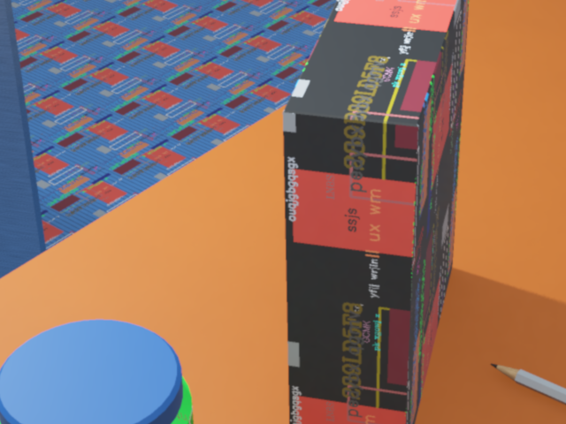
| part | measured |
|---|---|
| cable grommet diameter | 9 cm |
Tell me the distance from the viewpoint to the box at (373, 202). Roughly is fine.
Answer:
approx. 63 cm
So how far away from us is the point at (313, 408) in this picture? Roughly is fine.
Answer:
approx. 71 cm
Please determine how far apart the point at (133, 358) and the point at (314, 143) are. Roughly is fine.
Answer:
approx. 13 cm
